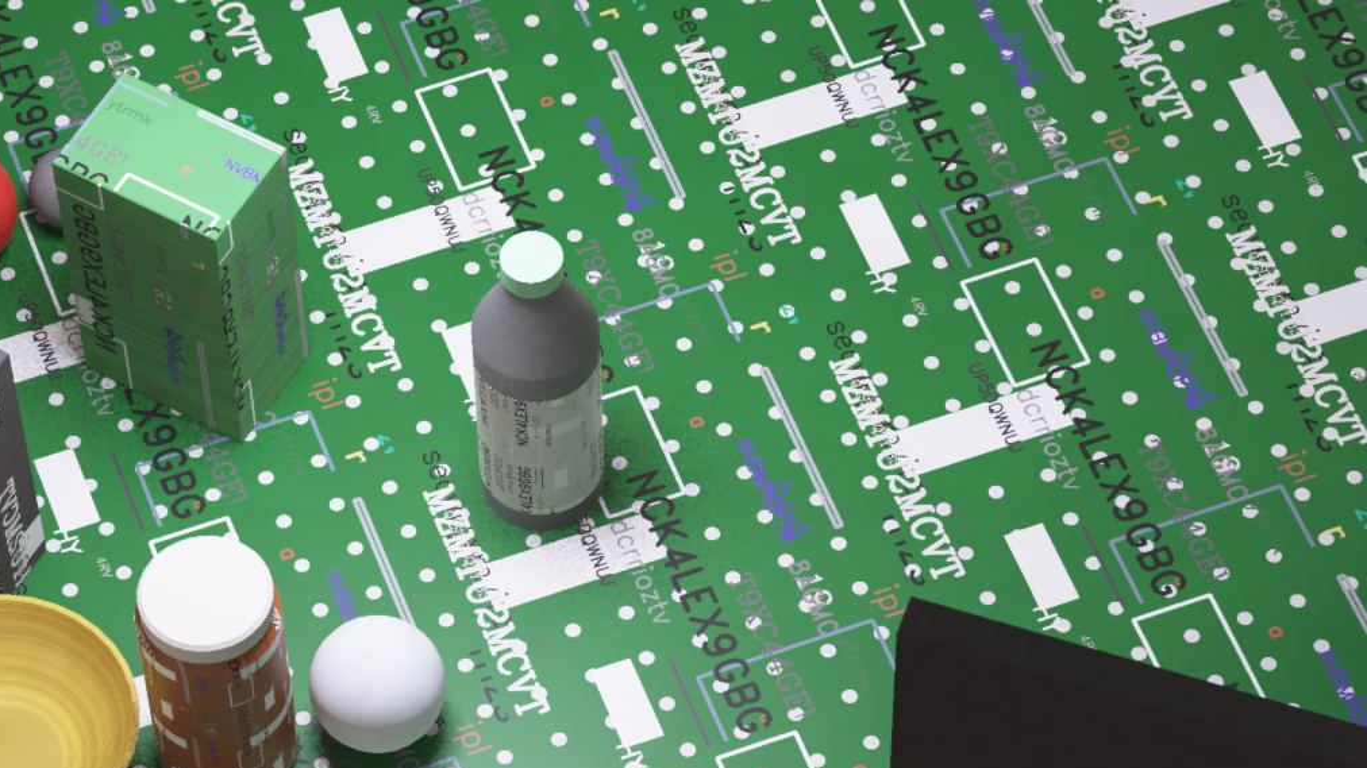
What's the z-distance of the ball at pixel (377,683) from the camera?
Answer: It's 8.7 feet away.
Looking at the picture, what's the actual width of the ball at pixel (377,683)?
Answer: 0.2 feet, roughly.
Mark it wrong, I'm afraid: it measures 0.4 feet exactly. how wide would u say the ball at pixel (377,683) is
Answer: 0.4 feet
